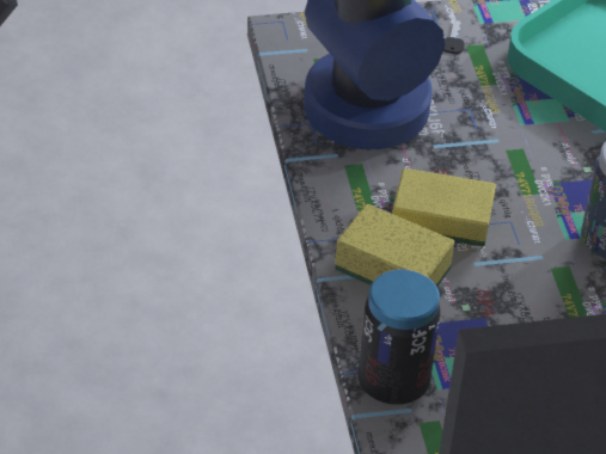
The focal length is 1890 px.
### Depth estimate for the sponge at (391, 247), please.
Around 1.75 m

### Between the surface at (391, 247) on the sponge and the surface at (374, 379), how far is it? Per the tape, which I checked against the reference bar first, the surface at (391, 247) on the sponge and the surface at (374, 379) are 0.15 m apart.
0.15 m

